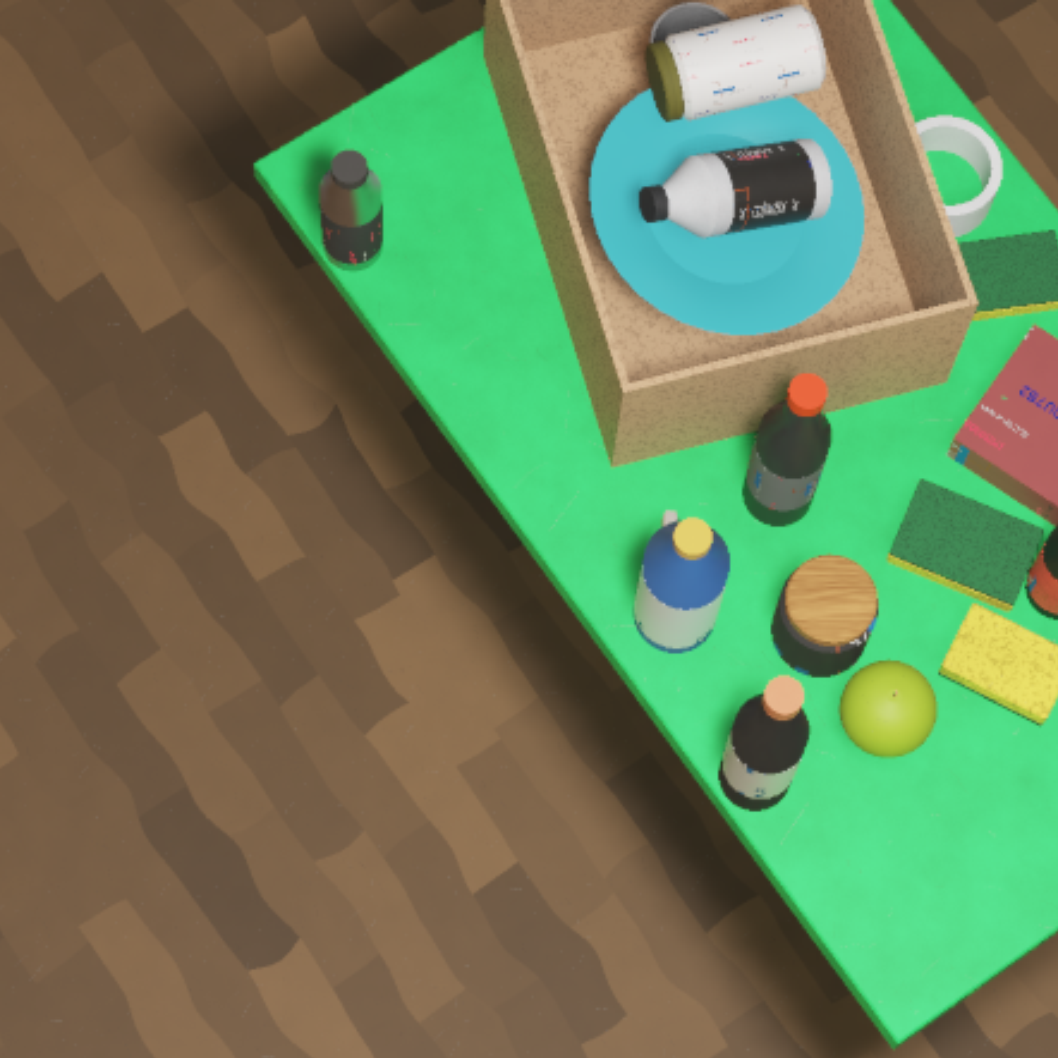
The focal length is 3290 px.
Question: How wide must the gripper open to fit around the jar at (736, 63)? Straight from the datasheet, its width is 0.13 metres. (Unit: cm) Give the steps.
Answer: Actual size = 13.0 cm (as stated)
So the width is 13.0 cm.
